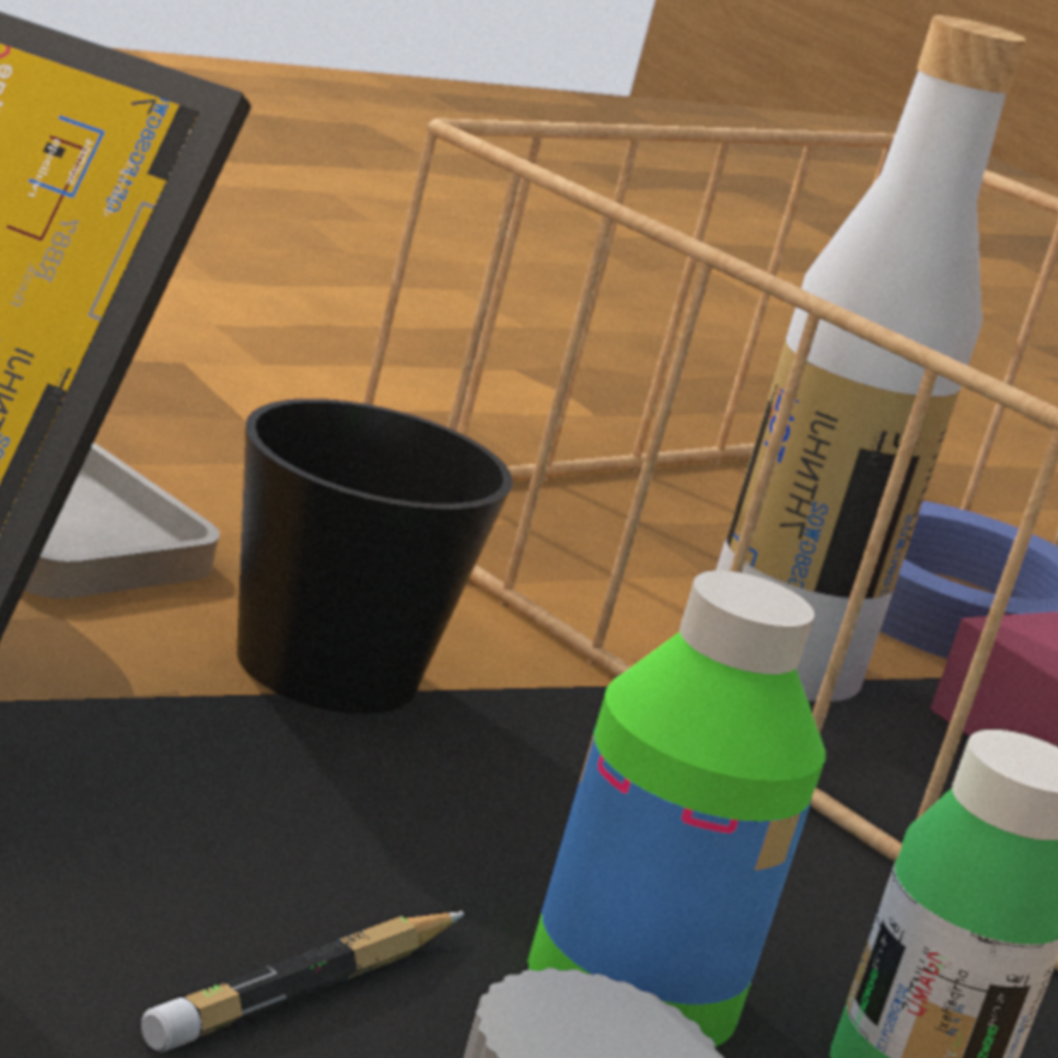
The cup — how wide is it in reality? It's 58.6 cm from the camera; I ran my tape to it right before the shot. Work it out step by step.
Distance = 58.6 cm (as stated)
Edges: (241, 547), (472, 568)
Span in the image = √((472 - 241)² + (568 - 547)²) = 232 px
Focal length ≈ 2370 px
True span = distance · span in the image / focal length = 58.6 · 232 / 2370 = 5.7 cm
